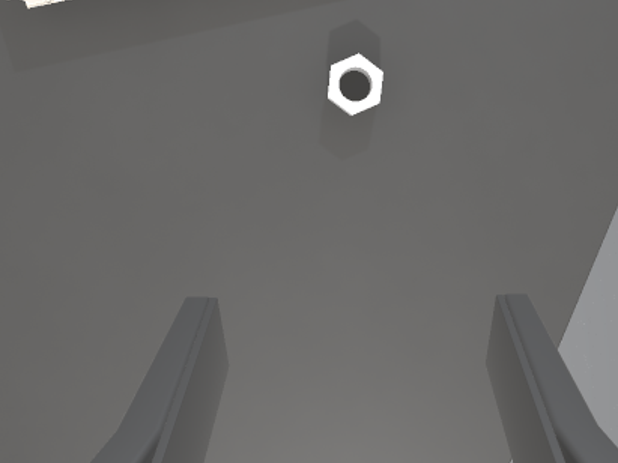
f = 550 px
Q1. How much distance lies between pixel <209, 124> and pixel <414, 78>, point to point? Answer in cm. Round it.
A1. 11 centimetres

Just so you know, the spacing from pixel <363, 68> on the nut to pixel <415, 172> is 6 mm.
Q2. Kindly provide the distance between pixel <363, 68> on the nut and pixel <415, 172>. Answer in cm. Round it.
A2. That 6 mm doesn't fit this picture. I'd estimate 6 centimetres.

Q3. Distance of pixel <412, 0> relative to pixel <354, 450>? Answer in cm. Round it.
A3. 25 centimetres

